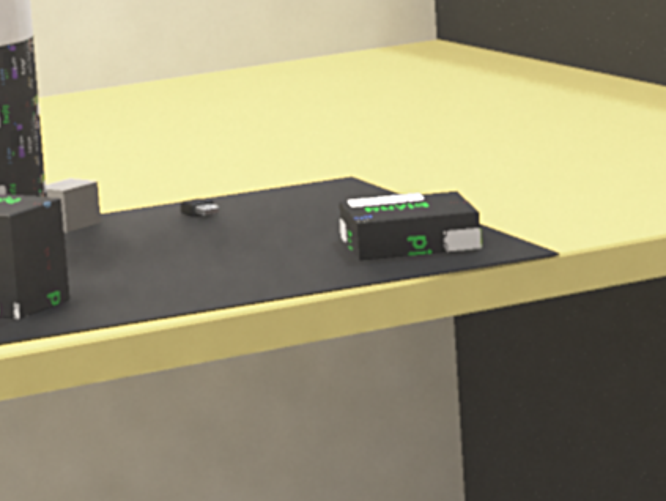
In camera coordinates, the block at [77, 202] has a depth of 2.23 m.
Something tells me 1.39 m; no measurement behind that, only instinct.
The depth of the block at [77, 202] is 2.23 m.
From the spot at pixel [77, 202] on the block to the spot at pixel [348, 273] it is 0.27 m.
